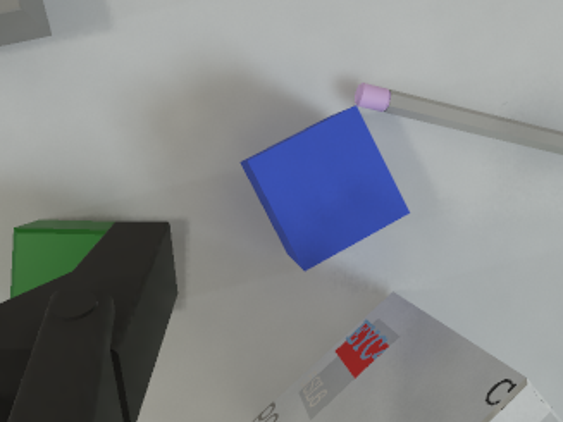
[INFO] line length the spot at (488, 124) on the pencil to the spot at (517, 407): 4 inches.
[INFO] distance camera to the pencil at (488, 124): 8 inches.
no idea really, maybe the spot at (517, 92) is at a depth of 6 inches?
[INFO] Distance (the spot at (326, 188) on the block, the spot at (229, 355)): 3 inches.
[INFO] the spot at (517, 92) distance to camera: 8 inches.
